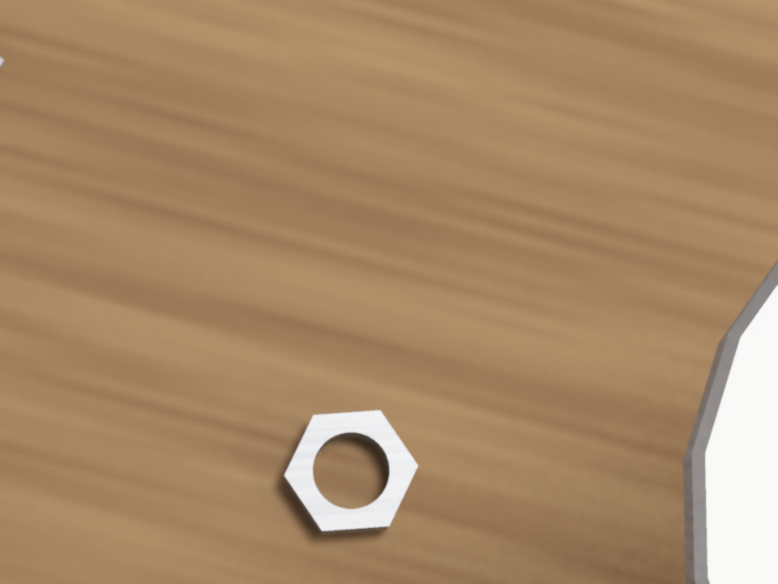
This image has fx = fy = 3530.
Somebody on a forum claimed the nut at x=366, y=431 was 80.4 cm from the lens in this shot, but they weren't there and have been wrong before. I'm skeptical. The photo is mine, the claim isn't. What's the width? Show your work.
Depth ≈ 58.7 cm
Edge pixels: (298, 447), (402, 497)
Apparent size = √((402 - 298)² + (497 - 447)²) = 115 px
True size = depth · apparent size / focal length = 58.7 · 115 / 3530 = 1.9 cm
